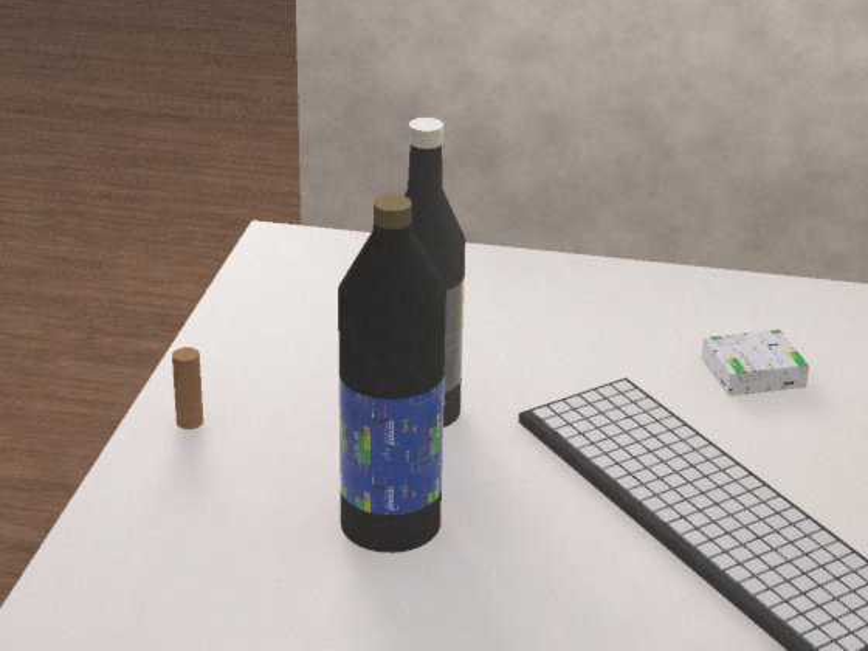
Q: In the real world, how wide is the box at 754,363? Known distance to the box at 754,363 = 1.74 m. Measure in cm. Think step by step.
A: Distance from the camera = 174.0 cm, as given
Edge pixels: (708, 367), (802, 357)
Size in pixels = √((802 − 708)² + (367 − 357)²) = 95 px
Focal length ≈ 1700 px
Actual size = distance from the camera × size in pixels / focal length = 174.0 × 95 / 1700 = 9.7 cm
